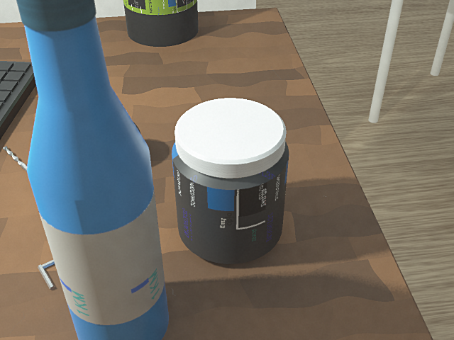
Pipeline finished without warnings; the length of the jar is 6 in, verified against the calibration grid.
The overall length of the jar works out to 6 in.
